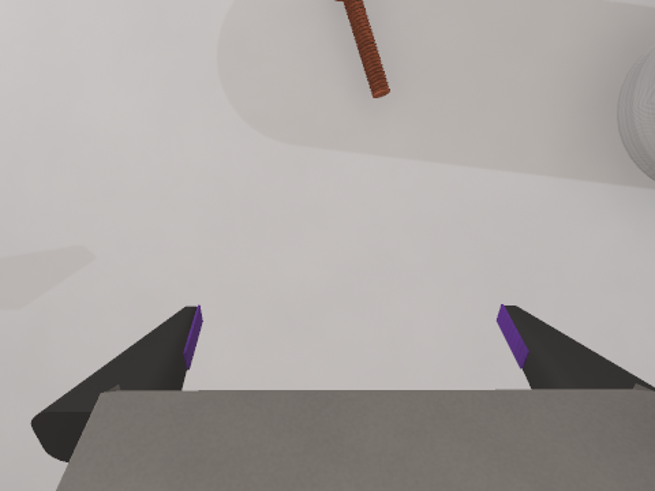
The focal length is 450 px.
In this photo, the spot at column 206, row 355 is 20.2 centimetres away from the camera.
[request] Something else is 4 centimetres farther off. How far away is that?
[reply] 24.2 centimetres
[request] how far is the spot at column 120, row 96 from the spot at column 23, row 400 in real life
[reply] about 14.8 centimetres
